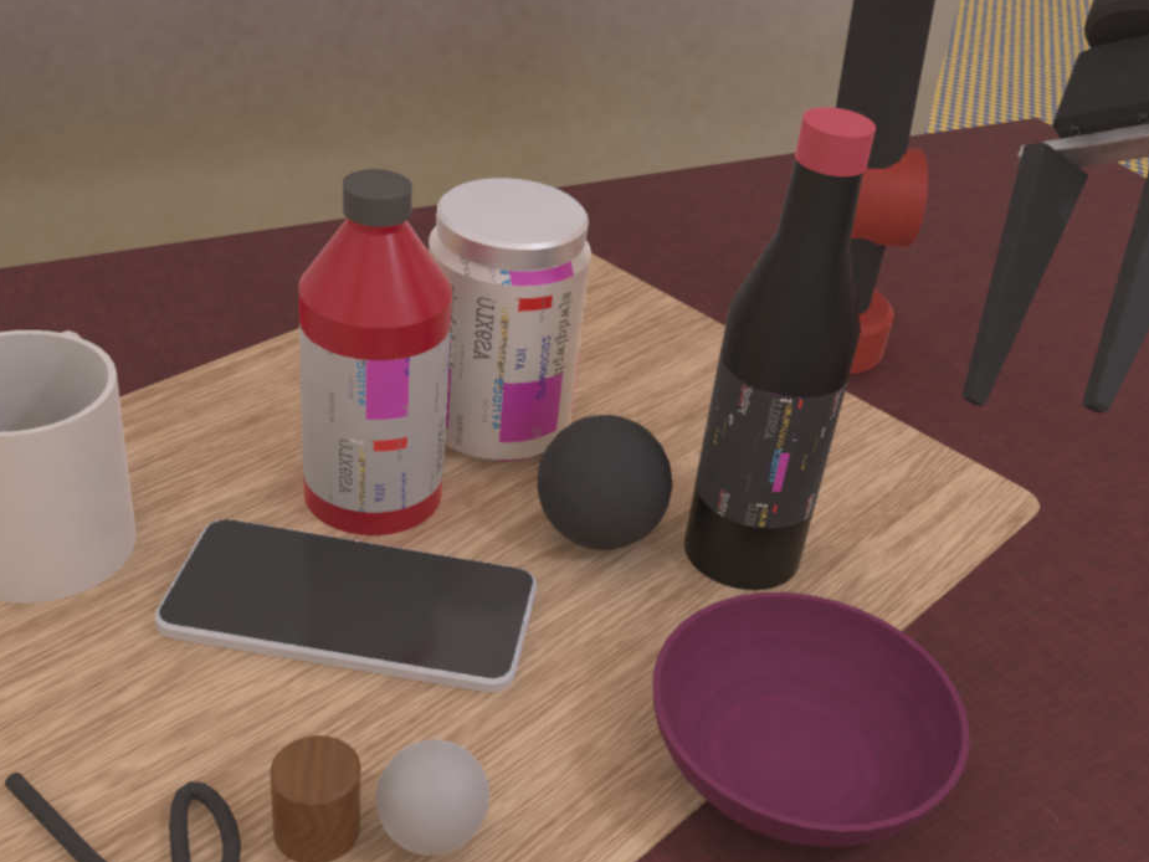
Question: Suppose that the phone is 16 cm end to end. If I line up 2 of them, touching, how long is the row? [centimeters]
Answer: 32cm

